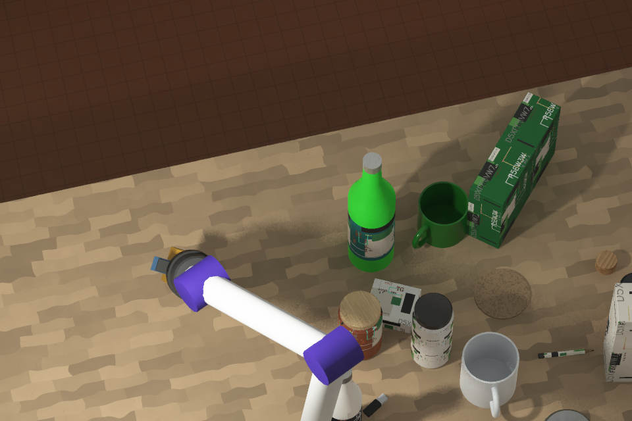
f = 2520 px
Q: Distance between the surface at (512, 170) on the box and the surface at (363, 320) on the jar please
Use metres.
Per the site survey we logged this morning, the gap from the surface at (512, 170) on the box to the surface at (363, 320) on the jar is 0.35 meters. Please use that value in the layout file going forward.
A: 0.35 meters.
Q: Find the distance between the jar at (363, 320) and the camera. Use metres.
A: Around 3.93 meters.
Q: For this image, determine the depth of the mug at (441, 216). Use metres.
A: Around 4.15 meters.
